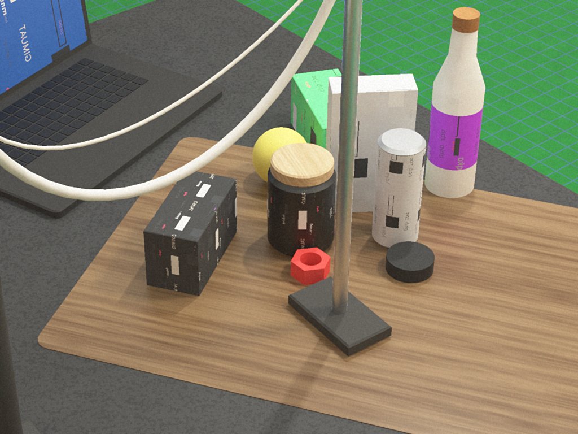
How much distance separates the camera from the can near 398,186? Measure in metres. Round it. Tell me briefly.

Roughly 1.5 m from the viewpoint.

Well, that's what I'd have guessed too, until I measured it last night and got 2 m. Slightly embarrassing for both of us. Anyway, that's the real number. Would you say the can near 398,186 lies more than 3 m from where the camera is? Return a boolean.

False

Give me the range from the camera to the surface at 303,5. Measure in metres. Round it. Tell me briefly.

That's 5.2 m.

